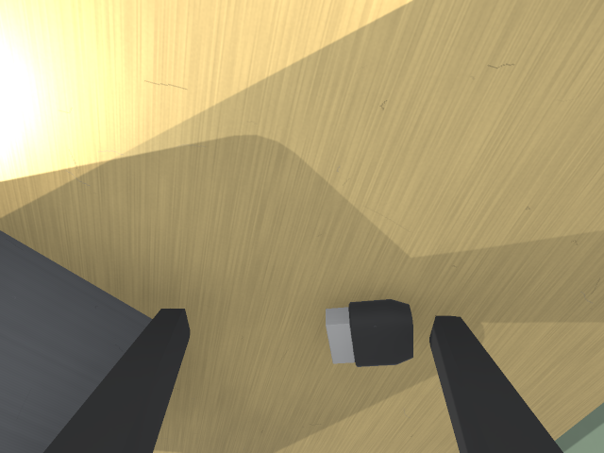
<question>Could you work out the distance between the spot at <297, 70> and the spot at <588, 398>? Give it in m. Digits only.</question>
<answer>0.178</answer>
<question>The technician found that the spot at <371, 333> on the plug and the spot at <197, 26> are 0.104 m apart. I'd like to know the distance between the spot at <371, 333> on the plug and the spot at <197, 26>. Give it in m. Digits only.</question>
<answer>0.104</answer>
